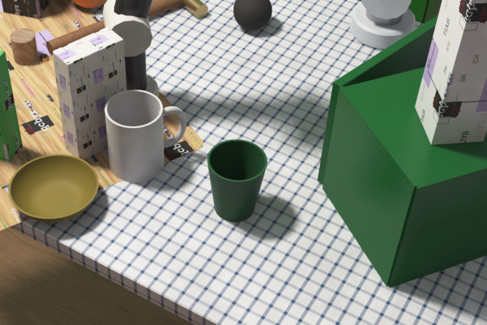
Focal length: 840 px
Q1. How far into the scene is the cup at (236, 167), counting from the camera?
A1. 1156 mm

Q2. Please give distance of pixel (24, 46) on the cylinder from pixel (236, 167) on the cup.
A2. 425 mm

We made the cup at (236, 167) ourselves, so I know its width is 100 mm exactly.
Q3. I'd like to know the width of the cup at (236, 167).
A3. 100 mm

